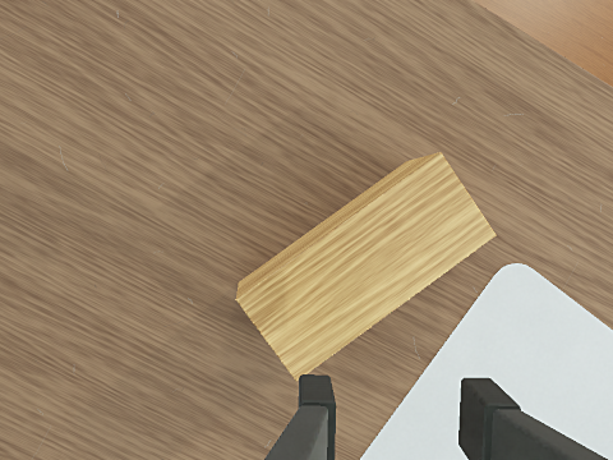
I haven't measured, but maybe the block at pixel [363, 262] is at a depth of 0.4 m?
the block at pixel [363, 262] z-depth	0.2 m
